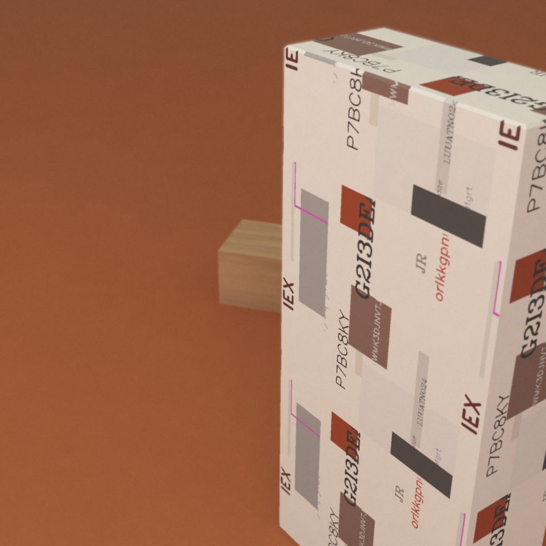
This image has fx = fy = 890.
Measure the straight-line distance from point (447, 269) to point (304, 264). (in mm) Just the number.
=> 63
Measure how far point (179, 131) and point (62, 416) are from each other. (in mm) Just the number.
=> 390
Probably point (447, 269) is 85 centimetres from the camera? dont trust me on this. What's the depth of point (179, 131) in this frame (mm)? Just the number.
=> 747
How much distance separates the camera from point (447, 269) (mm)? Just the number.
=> 227
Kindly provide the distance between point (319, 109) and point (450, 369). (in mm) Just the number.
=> 81
